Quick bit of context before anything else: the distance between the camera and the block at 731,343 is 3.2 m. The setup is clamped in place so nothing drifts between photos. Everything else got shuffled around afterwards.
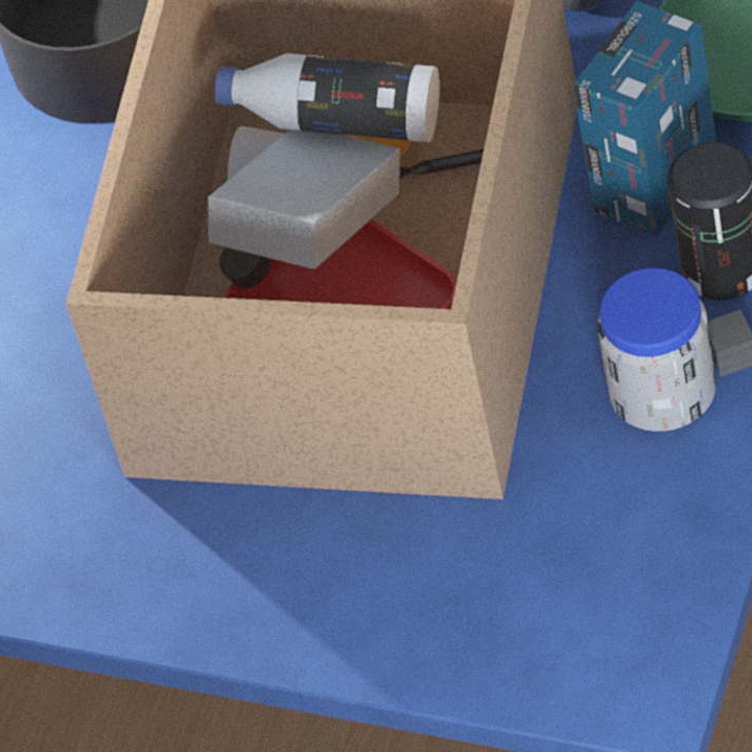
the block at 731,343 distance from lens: 3.2 m
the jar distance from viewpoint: 3.1 m
